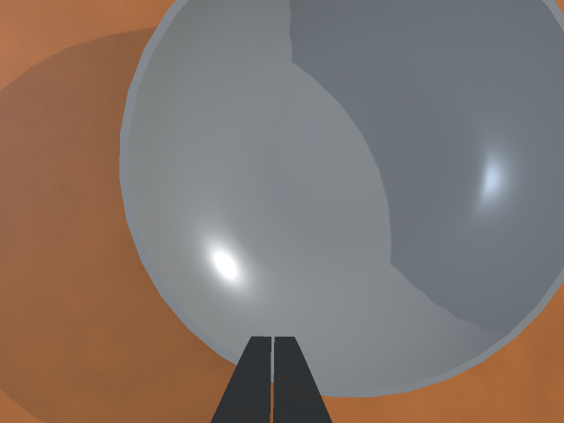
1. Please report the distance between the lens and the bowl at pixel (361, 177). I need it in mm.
239
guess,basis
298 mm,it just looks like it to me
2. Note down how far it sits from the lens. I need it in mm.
239
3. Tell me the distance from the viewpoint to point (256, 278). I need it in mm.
235
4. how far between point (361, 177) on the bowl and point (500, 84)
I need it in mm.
65
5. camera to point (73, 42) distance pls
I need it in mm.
229
